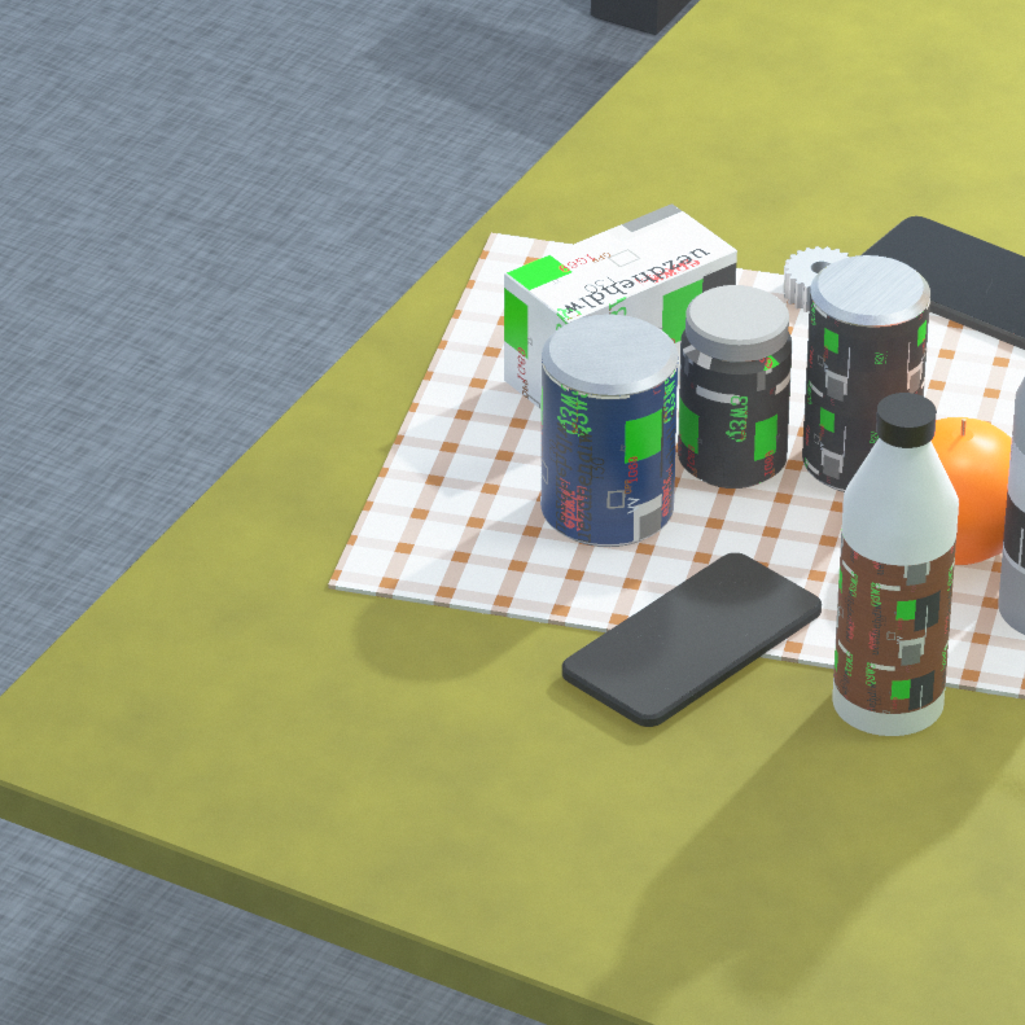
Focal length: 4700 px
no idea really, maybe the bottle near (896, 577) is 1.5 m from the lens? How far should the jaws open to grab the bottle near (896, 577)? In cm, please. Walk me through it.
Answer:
Distance from the camera ≈ 241.0 cm
Opposite edges: (840, 560), (953, 568)
Size in the image = √((953 − 840)² + (568 − 560)²) = 113 px
Physical size = distance from the camera × size in the image ÷ focal length = 241.0 × 113 ÷ 4700 = 5.8 cm
